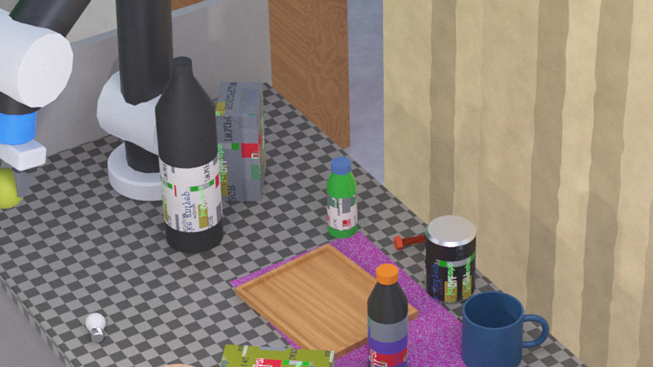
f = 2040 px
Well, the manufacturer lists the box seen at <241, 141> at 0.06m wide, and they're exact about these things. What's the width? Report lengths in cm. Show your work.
Physical size ≈ 6.0 cm (given)
No estimate is needed, so the answer is 6.0 cm.
